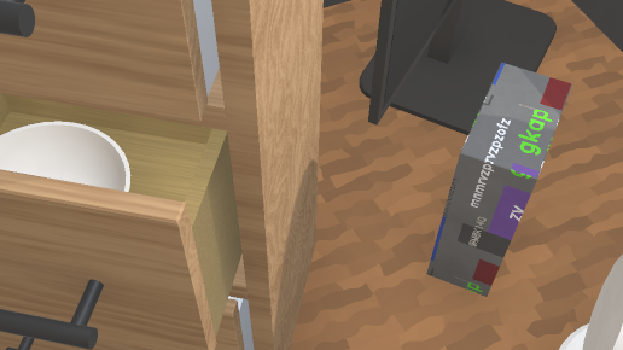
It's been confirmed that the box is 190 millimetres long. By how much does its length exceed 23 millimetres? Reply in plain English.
That would be 167 millimetres.
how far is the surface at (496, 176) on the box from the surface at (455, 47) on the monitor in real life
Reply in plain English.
324 millimetres
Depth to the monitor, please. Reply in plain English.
That's 794 millimetres.
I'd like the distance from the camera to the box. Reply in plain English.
That's 518 millimetres.
